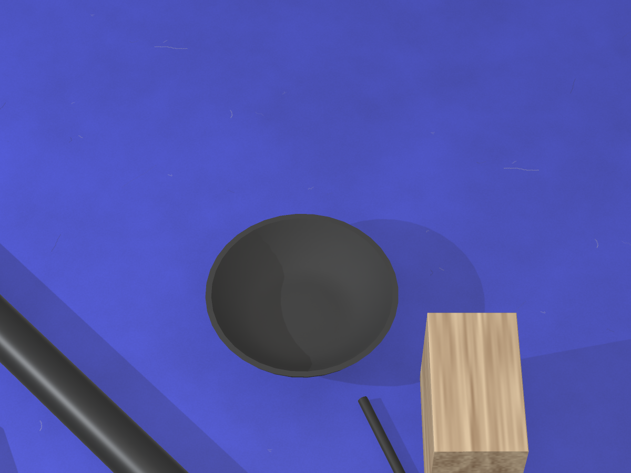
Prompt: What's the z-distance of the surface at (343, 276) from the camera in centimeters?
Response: 82.8 centimeters.

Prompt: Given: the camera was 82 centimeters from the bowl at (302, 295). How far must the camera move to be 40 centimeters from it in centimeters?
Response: 42 centimeters.

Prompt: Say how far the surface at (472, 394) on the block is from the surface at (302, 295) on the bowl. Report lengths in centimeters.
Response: 13.3 centimeters.

